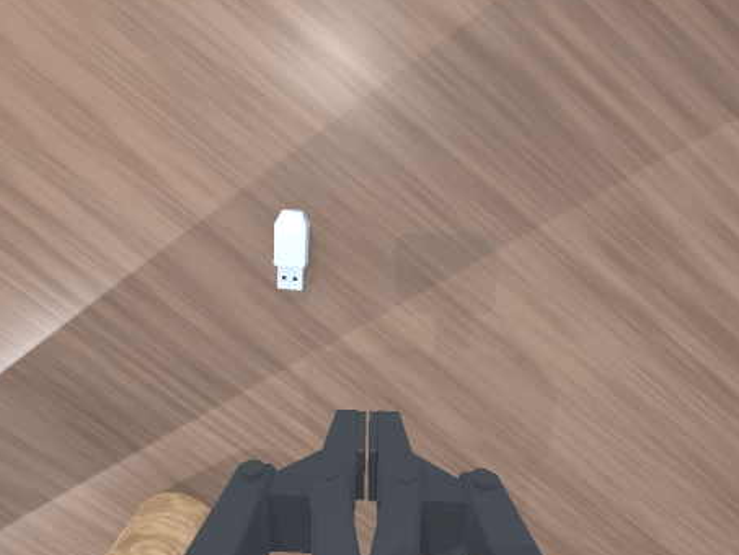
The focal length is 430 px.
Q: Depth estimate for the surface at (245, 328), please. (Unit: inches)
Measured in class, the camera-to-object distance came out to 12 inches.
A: 12 inches
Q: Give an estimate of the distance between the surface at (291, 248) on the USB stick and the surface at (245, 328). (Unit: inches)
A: approx. 3 inches
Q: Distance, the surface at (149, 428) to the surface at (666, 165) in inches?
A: approx. 16 inches
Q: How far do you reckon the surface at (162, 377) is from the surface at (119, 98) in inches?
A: approx. 7.8 inches
